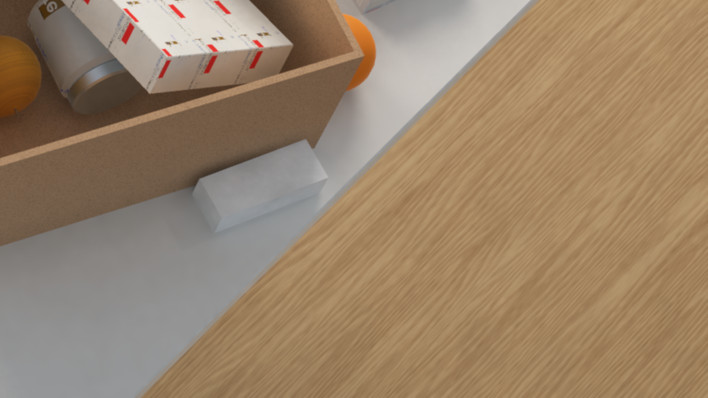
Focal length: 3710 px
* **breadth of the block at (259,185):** 0.05 metres
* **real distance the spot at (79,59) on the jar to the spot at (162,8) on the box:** 0.1 metres
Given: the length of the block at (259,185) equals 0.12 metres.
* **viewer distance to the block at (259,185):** 3.38 metres
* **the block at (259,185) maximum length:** 0.12 metres
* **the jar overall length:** 0.11 metres
